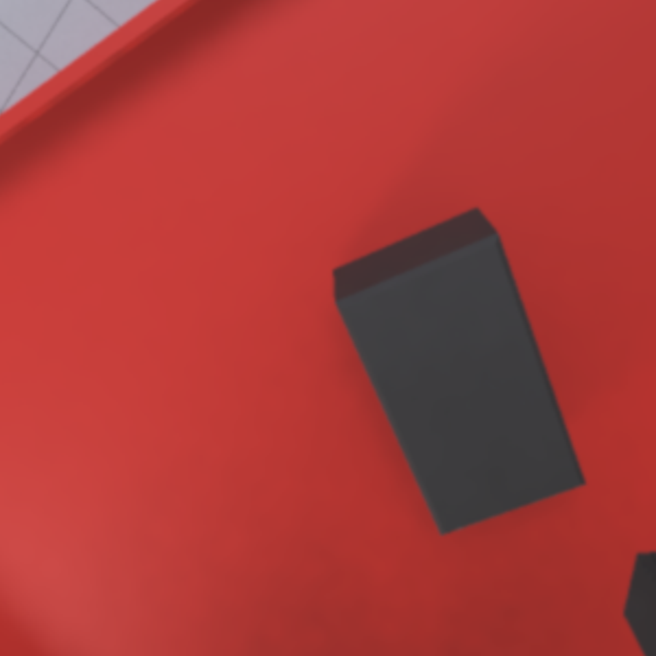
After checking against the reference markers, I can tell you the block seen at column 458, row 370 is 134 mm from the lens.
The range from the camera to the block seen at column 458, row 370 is 134 mm.
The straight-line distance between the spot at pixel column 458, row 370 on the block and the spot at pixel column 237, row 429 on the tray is 49 mm.
